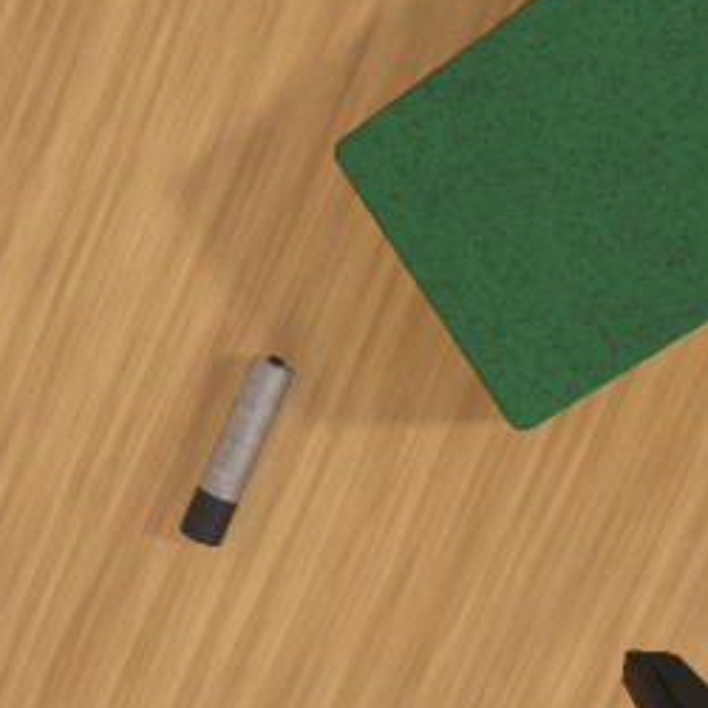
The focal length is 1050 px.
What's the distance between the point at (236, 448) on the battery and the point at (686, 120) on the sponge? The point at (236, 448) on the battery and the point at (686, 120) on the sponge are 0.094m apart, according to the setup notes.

0.094m

